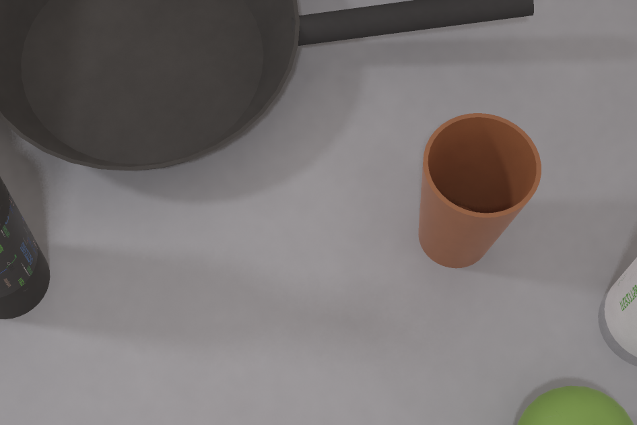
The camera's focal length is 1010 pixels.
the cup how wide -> 69 millimeters
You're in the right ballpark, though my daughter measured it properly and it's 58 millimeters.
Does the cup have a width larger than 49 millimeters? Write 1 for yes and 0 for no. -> 1
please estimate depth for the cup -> 583 millimeters
